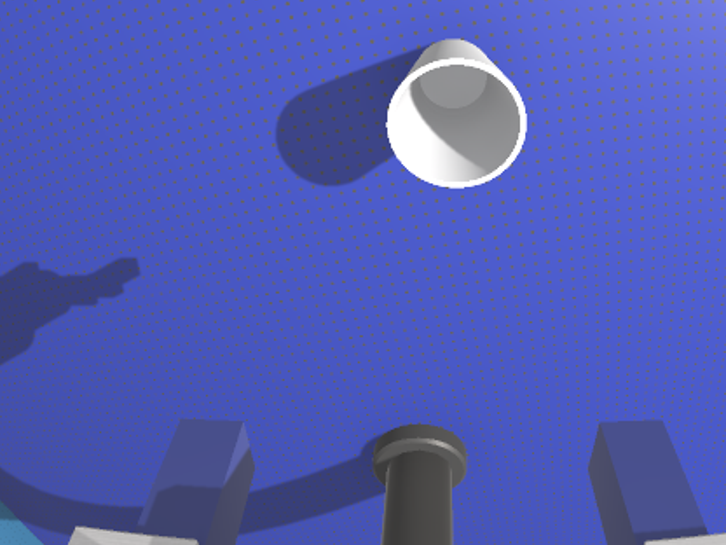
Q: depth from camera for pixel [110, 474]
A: 648 mm
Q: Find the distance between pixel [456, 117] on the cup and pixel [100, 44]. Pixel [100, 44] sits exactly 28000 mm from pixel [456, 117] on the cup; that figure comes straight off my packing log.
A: 28000 mm can't be right. It looks like about 244 mm.
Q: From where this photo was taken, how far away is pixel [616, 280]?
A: 437 mm
